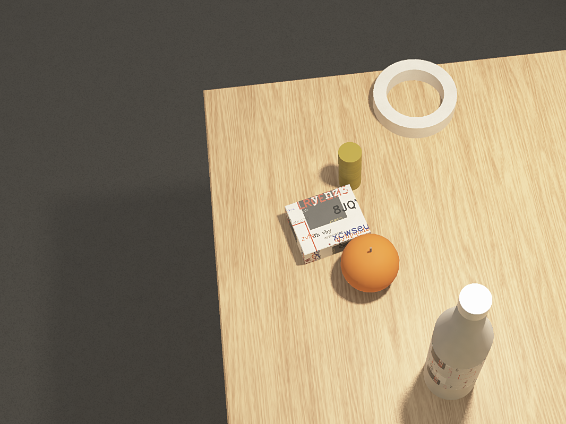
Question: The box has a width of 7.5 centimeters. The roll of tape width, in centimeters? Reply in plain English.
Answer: 9.4 cm

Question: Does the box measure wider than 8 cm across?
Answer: No.

